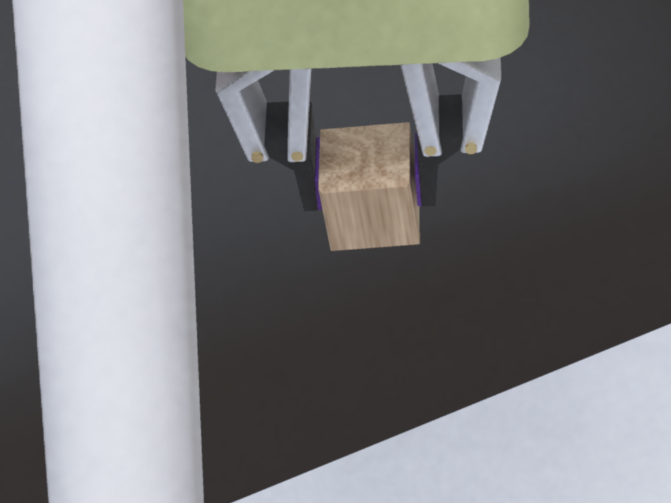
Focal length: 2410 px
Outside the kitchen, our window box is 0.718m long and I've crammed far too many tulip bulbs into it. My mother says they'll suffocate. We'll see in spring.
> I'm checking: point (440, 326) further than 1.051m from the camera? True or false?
true
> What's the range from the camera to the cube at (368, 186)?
0.904m
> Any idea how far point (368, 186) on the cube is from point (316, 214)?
0.381m
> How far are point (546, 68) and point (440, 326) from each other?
0.159m
